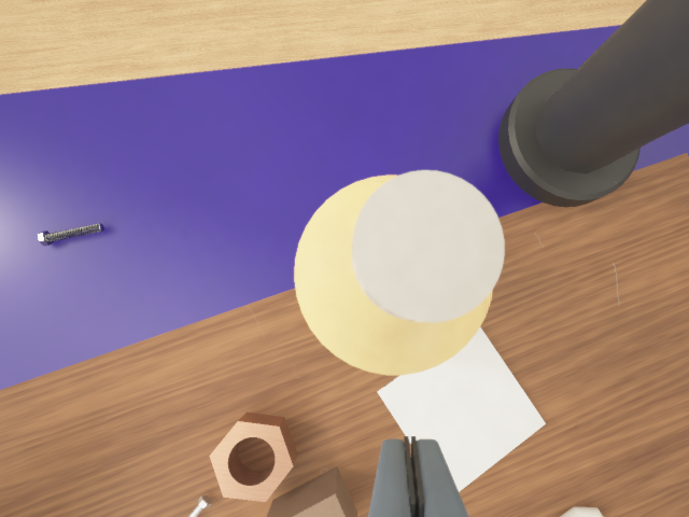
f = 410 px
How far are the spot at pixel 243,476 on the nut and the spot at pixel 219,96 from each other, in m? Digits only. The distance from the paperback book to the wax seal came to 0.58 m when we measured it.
0.23
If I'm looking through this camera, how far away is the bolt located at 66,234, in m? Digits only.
0.255
